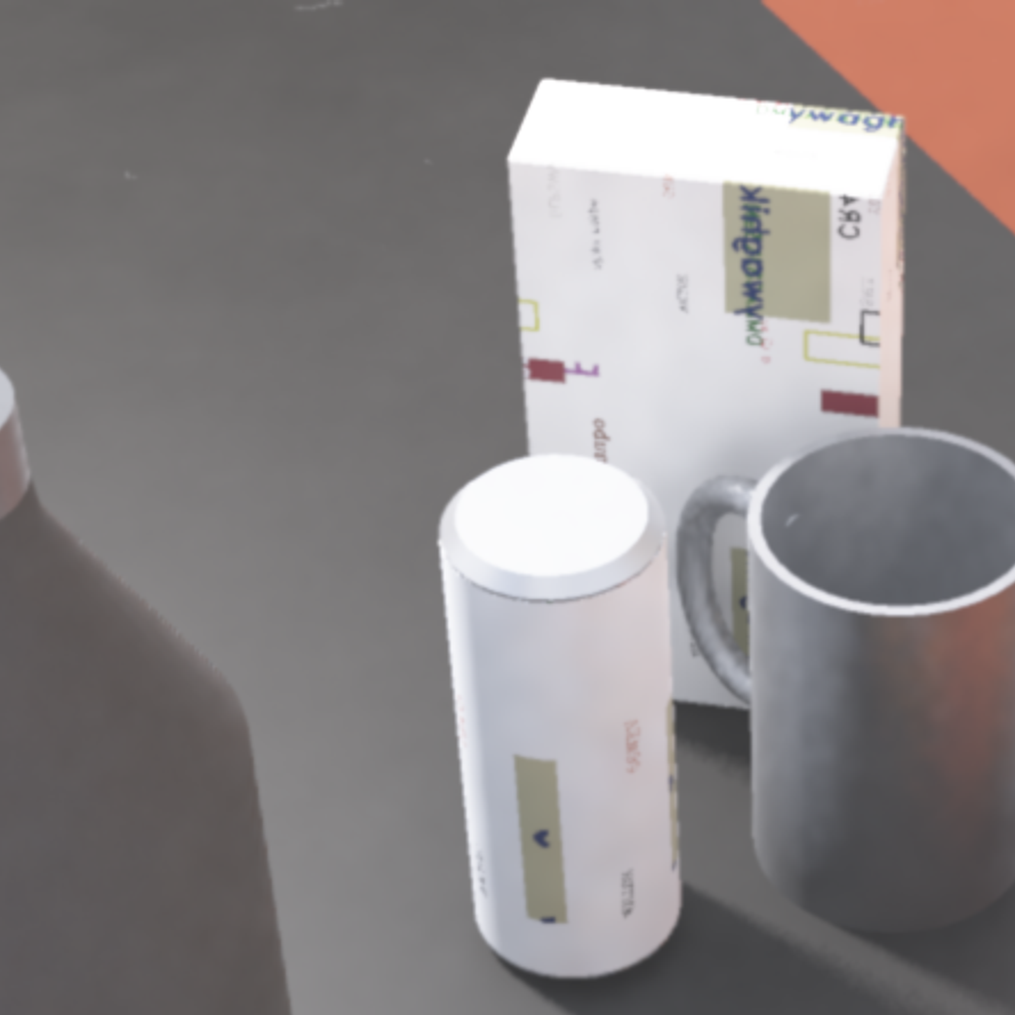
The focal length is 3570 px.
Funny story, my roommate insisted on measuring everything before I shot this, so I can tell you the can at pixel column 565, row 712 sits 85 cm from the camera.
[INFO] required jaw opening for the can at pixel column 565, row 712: 5.2 cm
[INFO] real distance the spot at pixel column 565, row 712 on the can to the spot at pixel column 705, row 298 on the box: 12.1 cm
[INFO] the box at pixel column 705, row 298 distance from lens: 89.9 cm
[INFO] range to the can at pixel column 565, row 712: 85 cm
